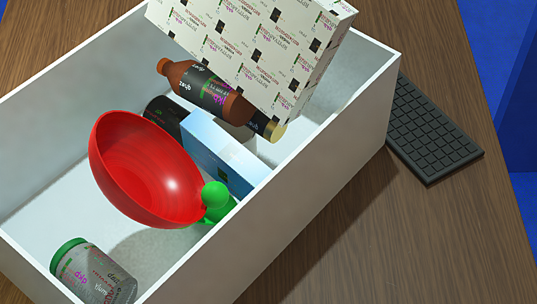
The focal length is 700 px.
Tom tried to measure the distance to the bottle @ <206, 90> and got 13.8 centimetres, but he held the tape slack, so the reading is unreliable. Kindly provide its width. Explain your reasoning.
Depth: about 111.8 cm
Edge pixels: (196, 105), (214, 73)
Apparent size = sqrt((214 - 196)^2 + (105 - 73)^2) = 37 px
True size = depth * apparent size / focal length = 111.8 * 37 / 700 = 5.9 cm
